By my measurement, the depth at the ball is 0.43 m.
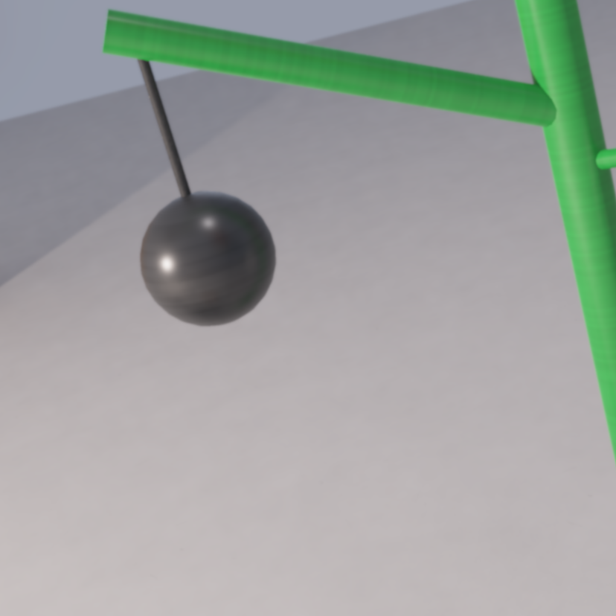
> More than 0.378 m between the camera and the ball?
yes
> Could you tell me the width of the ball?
about 0.057 m
